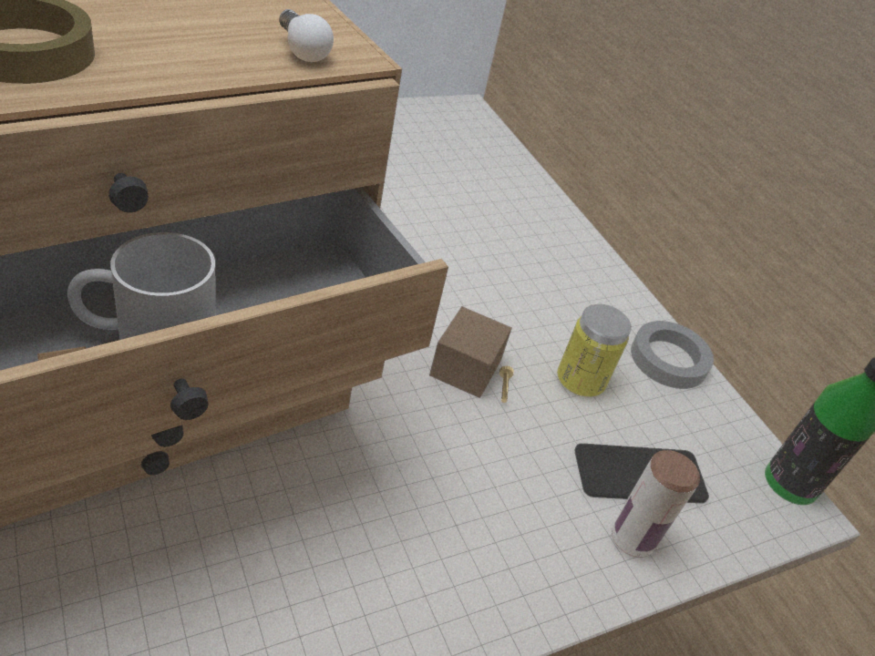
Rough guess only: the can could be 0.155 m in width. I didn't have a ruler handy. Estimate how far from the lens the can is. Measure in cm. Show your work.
True size ≈ 5.0 cm
Endpoints: (633, 490), (675, 517)
Apparent size = √((675 − 633)² + (517 − 490)²) = 50 px
Focal length ≈ 800 px
Depth = focal length × true size ÷ apparent size = 800 × 5.0 ÷ 50 = 80.0 cm
